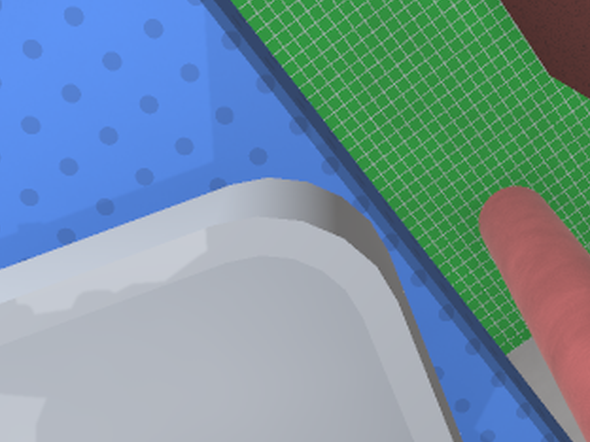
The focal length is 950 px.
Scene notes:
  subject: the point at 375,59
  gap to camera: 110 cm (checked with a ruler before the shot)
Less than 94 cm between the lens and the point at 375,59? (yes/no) No
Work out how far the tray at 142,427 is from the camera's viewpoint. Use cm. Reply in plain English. 22 cm.
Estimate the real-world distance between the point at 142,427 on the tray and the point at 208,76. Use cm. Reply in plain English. It comes to 8 cm.
